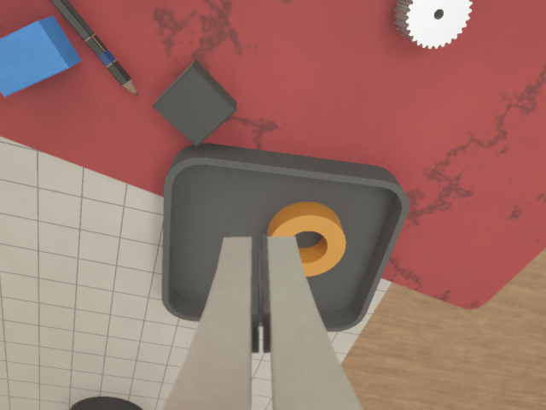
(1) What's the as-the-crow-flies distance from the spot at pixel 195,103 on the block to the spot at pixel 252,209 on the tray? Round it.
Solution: 0.1 m
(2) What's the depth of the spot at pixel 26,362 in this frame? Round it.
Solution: 0.4 m
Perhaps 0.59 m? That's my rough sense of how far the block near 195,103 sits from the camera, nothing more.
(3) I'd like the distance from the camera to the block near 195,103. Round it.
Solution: 0.24 m
